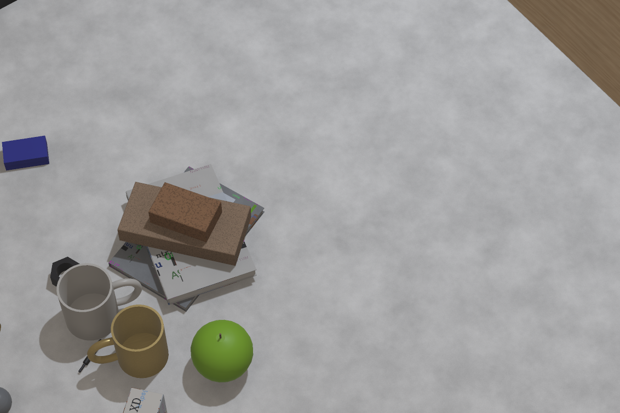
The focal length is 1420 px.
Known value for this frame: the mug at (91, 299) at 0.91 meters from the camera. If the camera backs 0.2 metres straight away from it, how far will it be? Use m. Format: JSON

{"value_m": 1.11}

